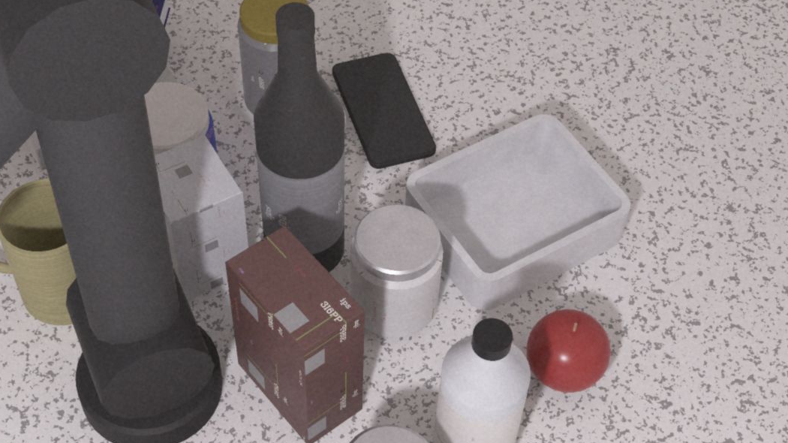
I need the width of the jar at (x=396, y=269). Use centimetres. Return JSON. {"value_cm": 7.8}
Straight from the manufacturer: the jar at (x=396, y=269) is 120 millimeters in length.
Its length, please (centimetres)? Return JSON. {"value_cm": 12}
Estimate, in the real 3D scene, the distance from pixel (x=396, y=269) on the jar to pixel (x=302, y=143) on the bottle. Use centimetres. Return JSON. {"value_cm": 13.2}
